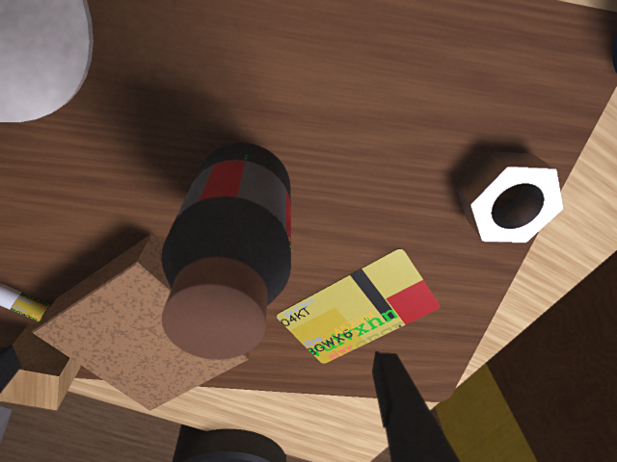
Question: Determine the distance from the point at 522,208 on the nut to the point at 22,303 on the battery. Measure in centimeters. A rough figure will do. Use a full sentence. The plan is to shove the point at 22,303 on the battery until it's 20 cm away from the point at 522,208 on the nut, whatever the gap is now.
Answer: The 3D distance between the point at 522,208 on the nut and the point at 22,303 on the battery comes to 27 cm.

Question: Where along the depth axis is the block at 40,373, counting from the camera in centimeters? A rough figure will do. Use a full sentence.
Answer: The block at 40,373 sits 22 cm from the camera.

